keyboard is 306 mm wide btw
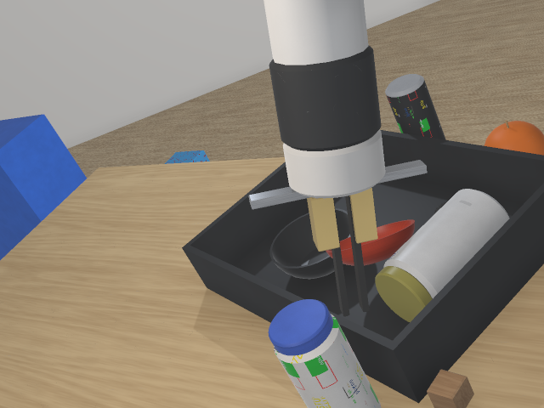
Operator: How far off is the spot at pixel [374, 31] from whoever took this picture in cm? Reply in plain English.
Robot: 393 cm.
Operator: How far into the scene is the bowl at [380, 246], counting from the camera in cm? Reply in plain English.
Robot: That's 78.8 cm.
